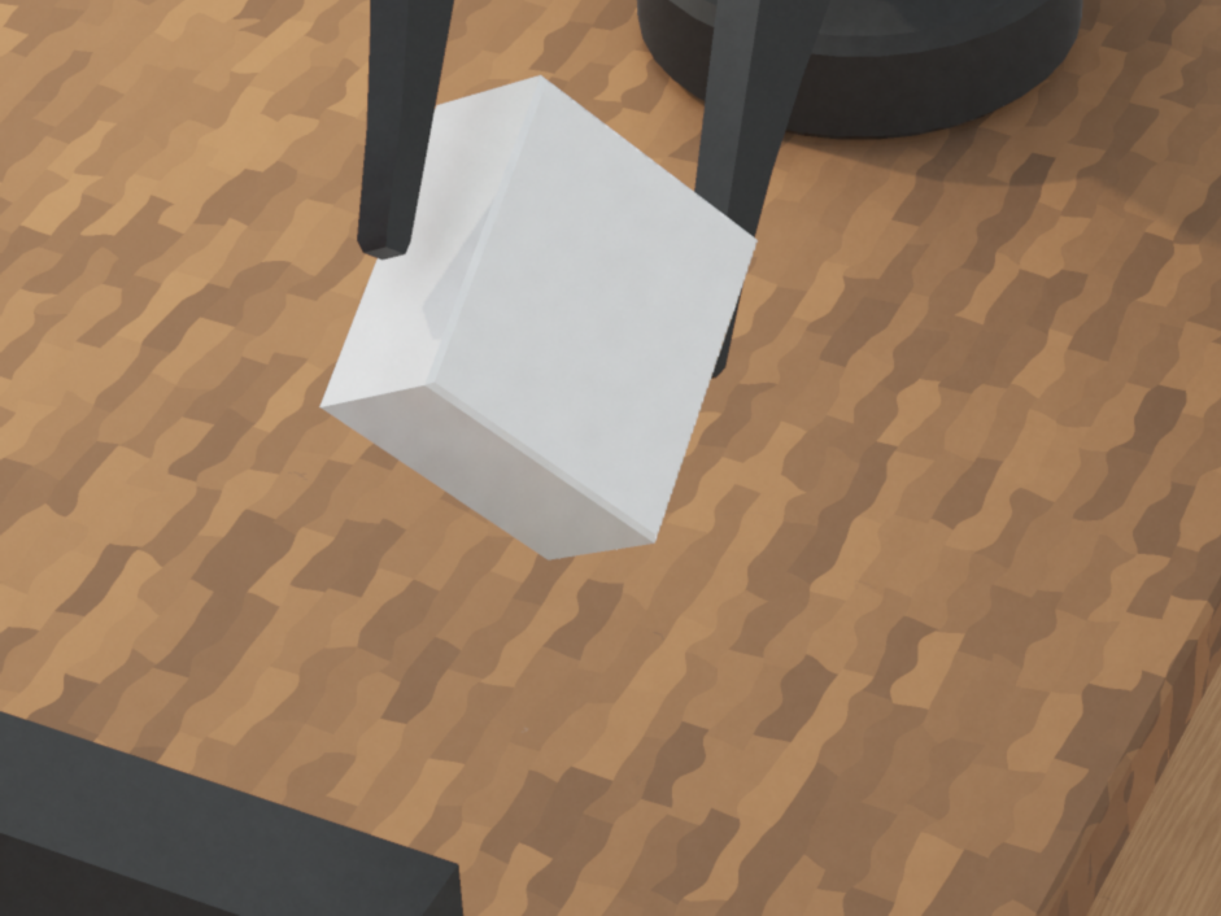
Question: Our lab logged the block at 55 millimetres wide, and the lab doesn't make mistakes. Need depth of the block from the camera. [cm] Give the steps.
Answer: True size ≈ 5.5 cm, as given
Edges: (390, 258), (708, 381)
Size in the image = √((708 - 390)² + (381 - 258)²) = 341 px
Focal length ≈ 4030 px
Depth = focal length × true size / size in the image = 4030 × 5.5 / 341 = 65.0 cm
